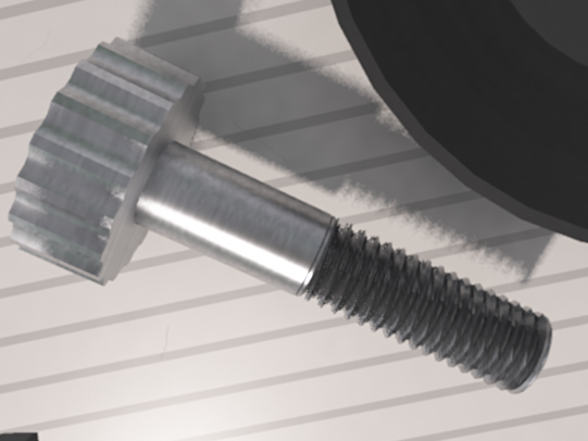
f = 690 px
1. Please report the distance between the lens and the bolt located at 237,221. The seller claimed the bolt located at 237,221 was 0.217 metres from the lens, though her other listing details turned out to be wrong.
0.14 metres
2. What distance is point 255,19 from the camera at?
0.162 metres
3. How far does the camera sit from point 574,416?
0.18 metres
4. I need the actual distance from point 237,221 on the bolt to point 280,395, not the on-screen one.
0.067 metres
